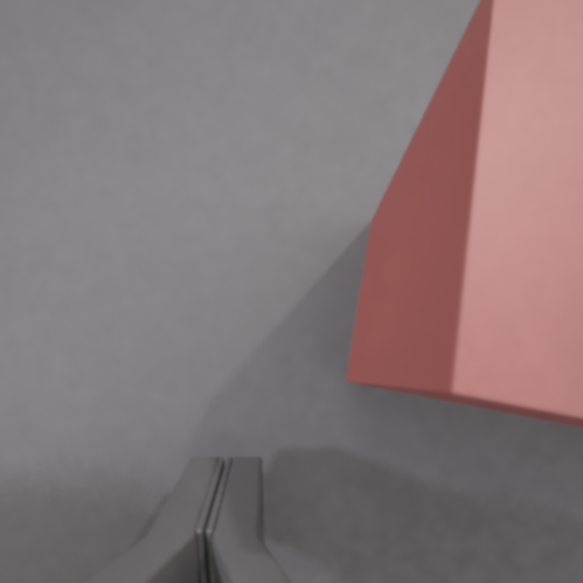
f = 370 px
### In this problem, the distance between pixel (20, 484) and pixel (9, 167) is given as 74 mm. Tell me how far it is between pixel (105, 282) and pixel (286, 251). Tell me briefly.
Straight line: 43 mm.

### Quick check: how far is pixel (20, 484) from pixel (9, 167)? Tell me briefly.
Straight line: 74 mm.

